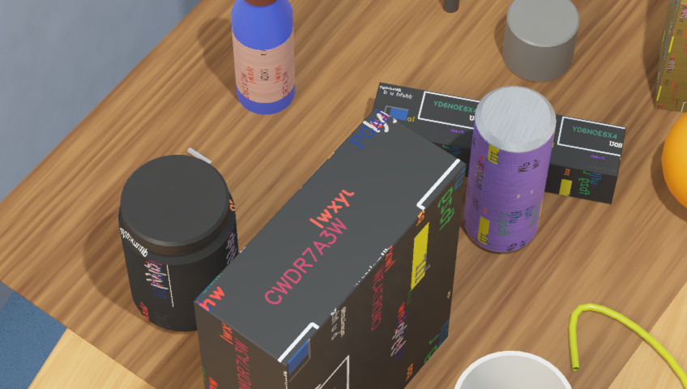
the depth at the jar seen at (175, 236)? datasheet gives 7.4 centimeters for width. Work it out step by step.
Real size = 7.4 cm (given)
Opposite edges: (123, 247), (237, 238)
Size in pixels = √((237 − 123)² + (247 − 238)²) = 114 px
Focal length ≈ 1860 px
Distance from the camera = focal length × real size / size in pixels = 1860 × 7.4 / 114 = 120.7 cm
